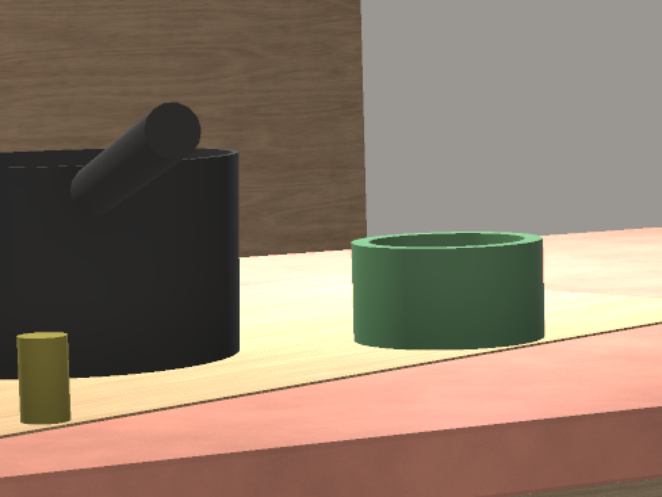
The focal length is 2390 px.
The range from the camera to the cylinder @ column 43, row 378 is 37 inches.
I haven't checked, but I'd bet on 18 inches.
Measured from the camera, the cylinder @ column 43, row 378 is 37 inches away.
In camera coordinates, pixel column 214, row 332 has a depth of 44 inches.
